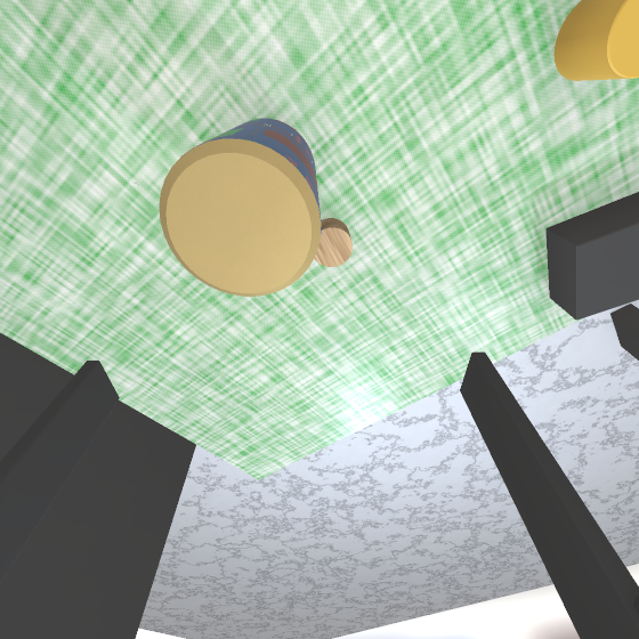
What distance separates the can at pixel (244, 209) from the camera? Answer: 128 millimetres.
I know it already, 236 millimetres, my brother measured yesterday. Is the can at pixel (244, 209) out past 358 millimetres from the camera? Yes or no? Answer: No.
